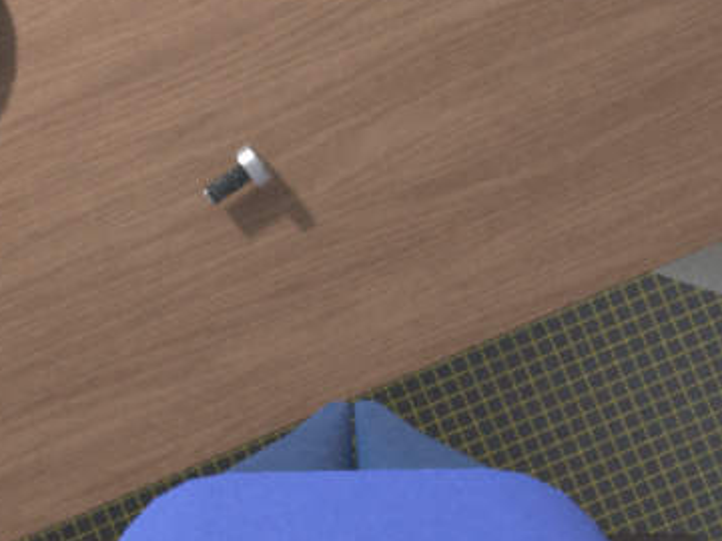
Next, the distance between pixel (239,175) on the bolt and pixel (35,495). Just about 275 mm.
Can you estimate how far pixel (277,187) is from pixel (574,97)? They're about 220 mm apart.
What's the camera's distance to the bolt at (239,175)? It's roughly 392 mm from the lens.
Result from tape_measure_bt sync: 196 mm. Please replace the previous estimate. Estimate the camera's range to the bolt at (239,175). No need to estimate: it's 196 mm.
